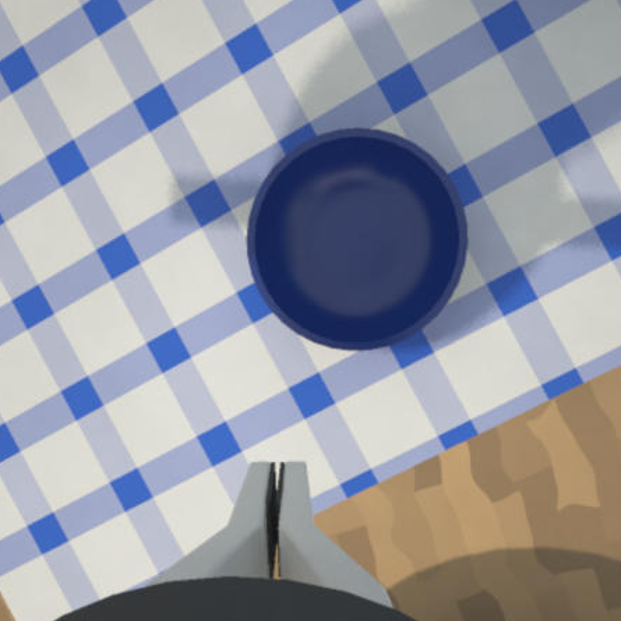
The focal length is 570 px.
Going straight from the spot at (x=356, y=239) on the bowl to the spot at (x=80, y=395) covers 135 mm.
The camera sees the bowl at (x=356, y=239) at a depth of 220 mm.
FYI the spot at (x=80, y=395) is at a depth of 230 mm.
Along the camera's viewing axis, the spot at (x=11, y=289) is 232 mm out.
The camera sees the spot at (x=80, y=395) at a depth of 230 mm.
